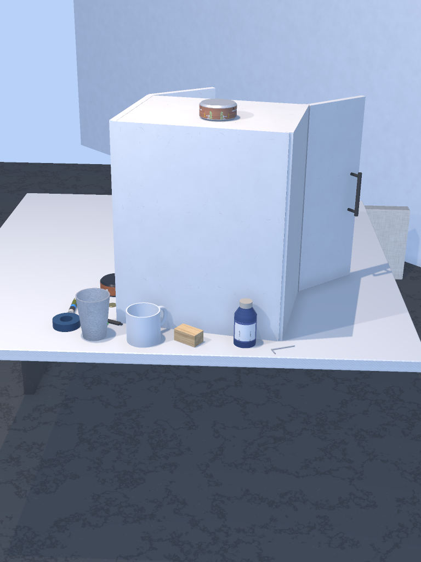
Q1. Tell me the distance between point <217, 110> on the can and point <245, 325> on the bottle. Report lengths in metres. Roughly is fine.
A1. Around 0.5 m, point to point.

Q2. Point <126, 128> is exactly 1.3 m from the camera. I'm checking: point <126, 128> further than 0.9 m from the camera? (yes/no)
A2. yes

